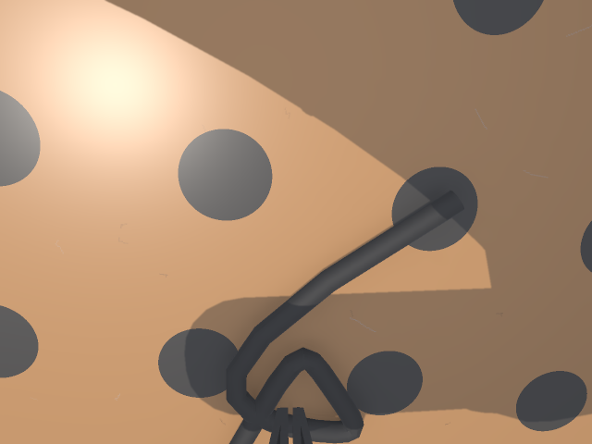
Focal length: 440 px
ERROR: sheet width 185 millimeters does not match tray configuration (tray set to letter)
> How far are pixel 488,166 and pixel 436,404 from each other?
81 millimeters.
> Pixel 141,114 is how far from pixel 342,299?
76 millimeters.
